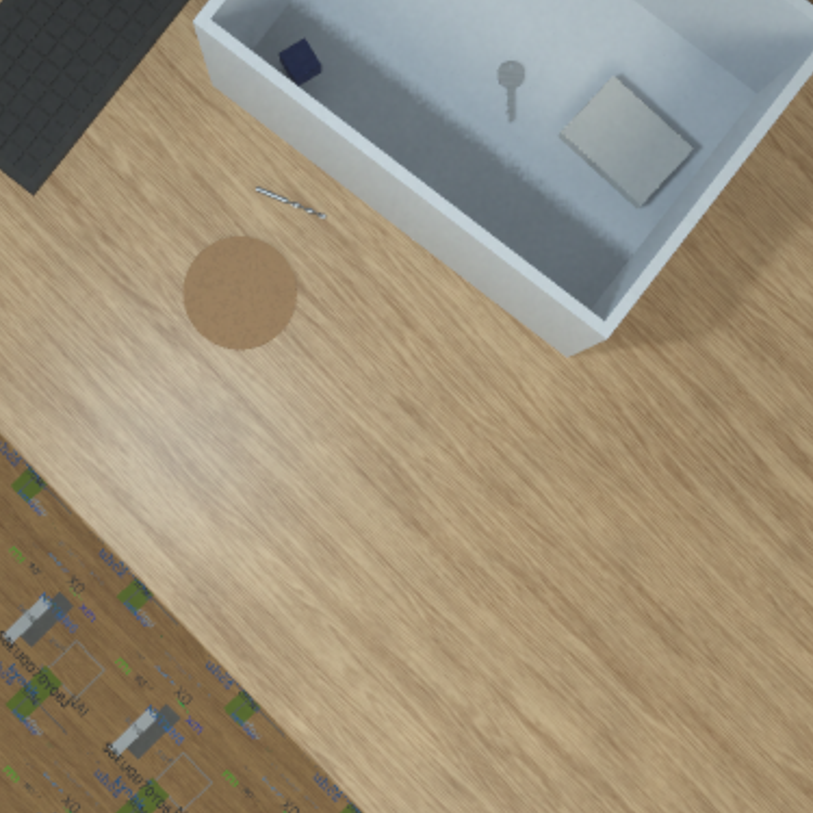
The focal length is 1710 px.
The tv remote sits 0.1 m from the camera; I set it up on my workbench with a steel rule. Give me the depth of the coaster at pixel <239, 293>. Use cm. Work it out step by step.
Real size ≈ 10.0 cm
Endpoints: (183, 292), (295, 292)
Size in pixels = 295 - 183 = 112 px
Depth = focal length × real size / size in pixels = 1710 × 10.0 / 112 = 152.7 cm
